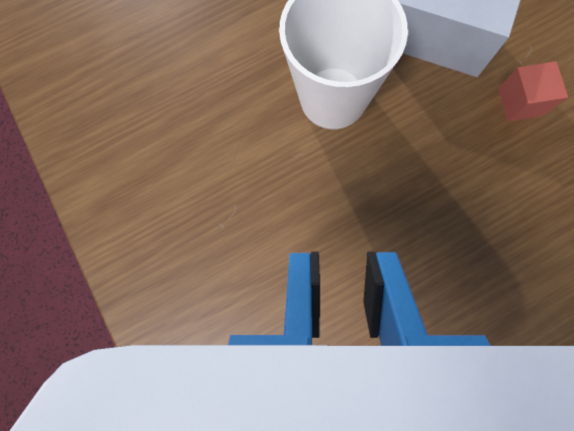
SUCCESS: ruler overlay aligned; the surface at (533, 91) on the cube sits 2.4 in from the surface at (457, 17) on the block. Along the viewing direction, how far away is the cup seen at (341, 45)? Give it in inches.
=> approximately 9 in
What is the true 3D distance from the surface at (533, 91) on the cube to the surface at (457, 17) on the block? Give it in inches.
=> 2.4 in
